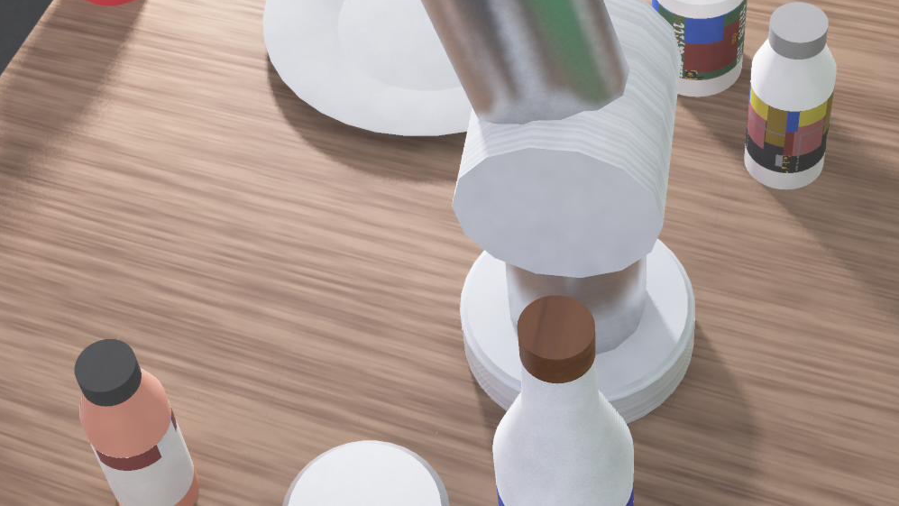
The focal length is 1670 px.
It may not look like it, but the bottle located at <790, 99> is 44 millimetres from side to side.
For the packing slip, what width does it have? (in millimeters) 44 millimetres
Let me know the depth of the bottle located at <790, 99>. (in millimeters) 899 millimetres
